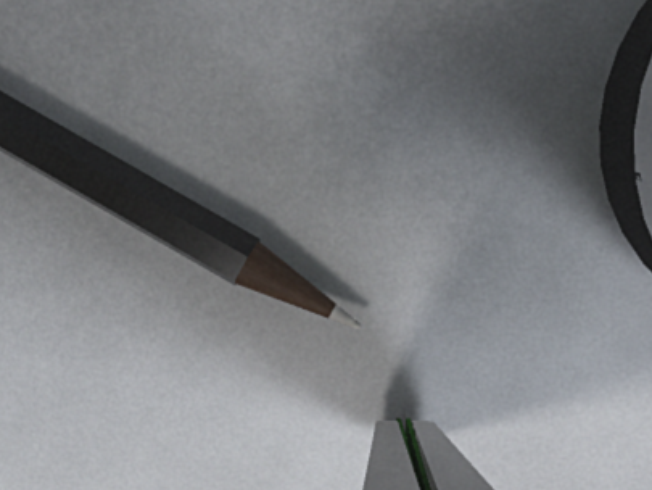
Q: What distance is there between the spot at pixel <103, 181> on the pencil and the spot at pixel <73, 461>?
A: Close to 5.7 cm.
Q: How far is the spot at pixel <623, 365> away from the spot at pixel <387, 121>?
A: About 5.5 cm apart.
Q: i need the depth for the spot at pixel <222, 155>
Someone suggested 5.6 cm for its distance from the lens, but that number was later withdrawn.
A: That's 10.2 cm.
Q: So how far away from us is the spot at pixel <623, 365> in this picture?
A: 10.3 cm, roughly.
